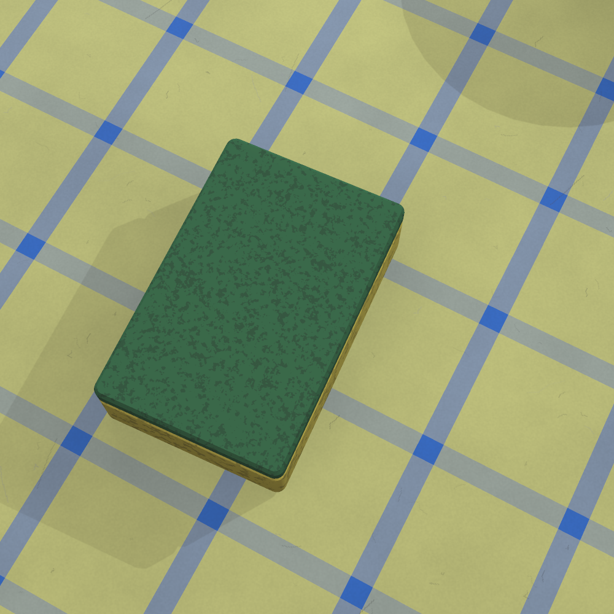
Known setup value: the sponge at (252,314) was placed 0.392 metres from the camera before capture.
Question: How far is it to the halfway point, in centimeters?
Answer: 19.6 centimetres

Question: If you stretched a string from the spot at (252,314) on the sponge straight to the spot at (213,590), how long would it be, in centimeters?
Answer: 10 centimetres

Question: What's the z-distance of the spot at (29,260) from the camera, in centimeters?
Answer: 43.5 centimetres

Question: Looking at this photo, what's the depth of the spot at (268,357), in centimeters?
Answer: 38.6 centimetres

